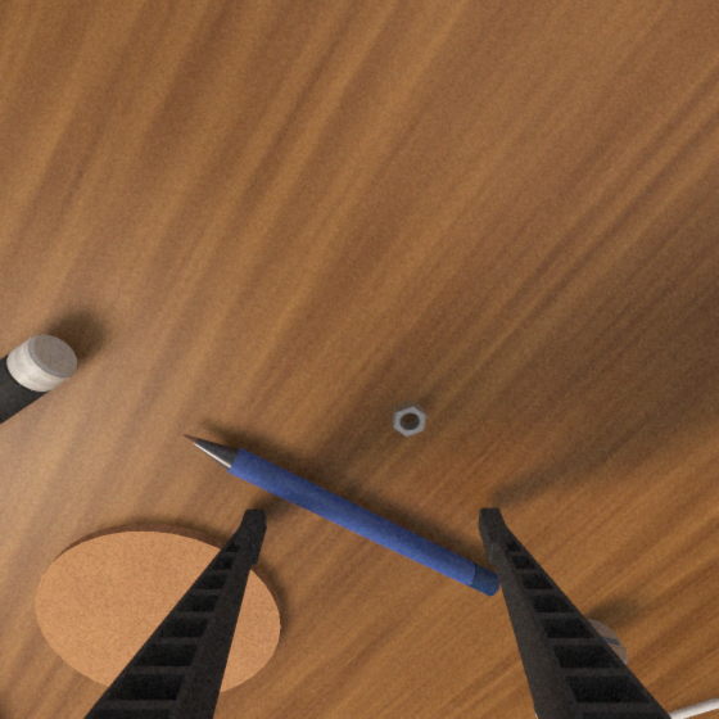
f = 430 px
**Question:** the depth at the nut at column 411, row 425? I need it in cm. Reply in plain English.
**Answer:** Approximately 14.1 cm.

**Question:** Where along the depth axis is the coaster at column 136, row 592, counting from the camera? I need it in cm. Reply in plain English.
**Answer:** The coaster at column 136, row 592 sits about 16.3 cm away.

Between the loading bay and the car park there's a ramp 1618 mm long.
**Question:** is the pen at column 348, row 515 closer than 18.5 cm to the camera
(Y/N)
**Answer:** Y

